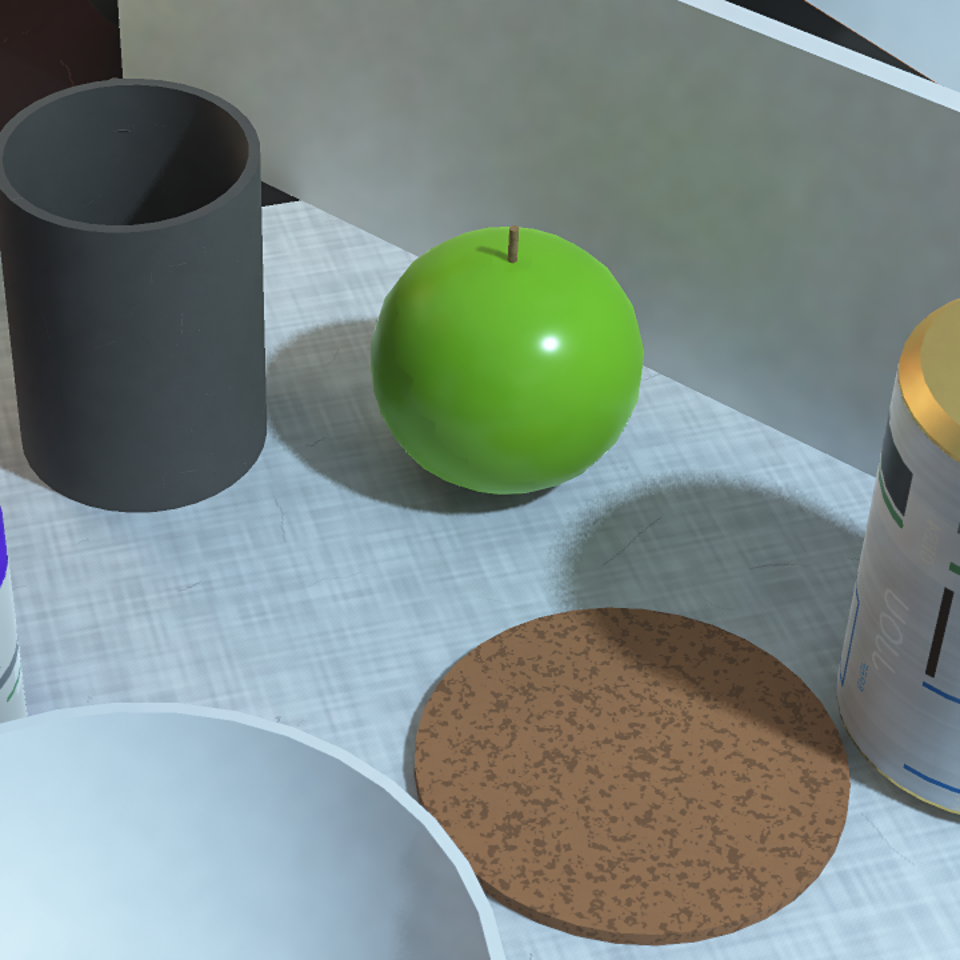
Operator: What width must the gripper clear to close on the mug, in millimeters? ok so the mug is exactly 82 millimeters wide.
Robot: 82 millimeters
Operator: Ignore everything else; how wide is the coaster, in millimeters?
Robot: 127 millimeters
